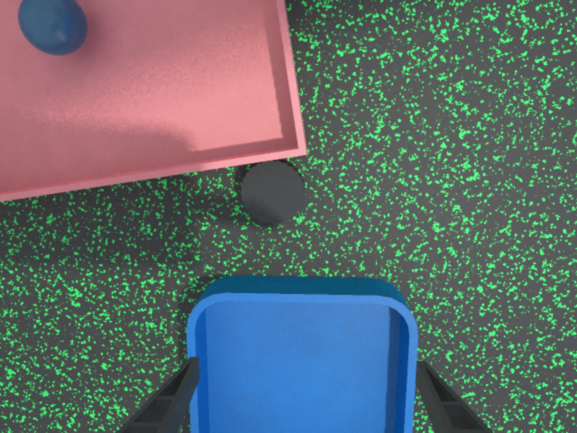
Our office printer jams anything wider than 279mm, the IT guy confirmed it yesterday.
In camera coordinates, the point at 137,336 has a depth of 341mm.
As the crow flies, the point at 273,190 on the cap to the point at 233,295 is 71mm.
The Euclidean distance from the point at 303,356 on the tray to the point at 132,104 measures 209mm.
